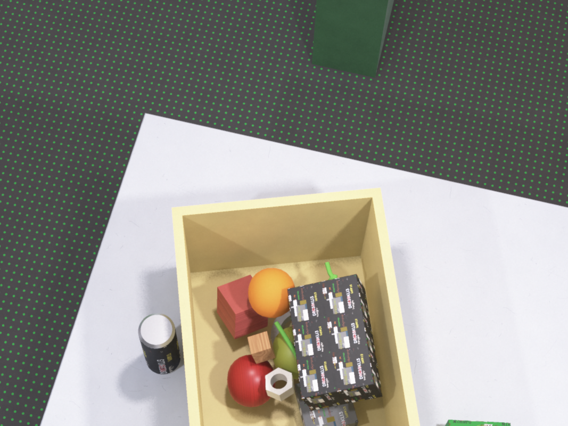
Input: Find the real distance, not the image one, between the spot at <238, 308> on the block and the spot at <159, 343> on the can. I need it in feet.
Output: 0.4 ft.
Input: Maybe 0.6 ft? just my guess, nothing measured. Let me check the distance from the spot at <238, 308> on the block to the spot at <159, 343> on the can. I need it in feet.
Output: 0.4 ft.
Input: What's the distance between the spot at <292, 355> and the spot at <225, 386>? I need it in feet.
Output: 0.5 ft.
